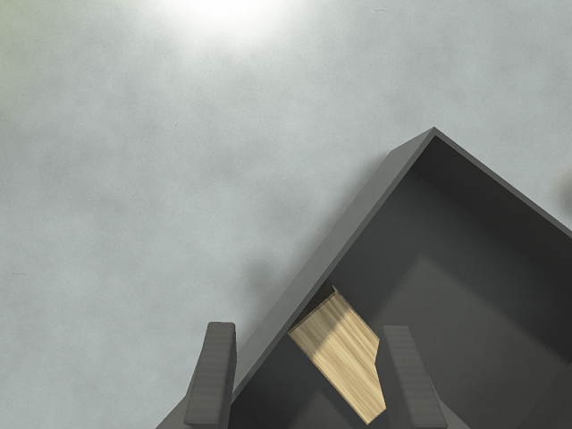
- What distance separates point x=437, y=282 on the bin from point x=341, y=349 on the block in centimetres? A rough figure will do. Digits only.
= 7
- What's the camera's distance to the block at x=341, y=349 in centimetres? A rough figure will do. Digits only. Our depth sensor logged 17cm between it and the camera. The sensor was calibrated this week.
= 17
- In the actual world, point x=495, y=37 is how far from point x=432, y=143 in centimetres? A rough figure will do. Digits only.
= 10
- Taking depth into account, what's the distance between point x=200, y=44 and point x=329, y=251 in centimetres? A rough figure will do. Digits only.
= 13
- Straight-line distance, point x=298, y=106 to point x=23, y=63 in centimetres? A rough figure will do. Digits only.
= 15
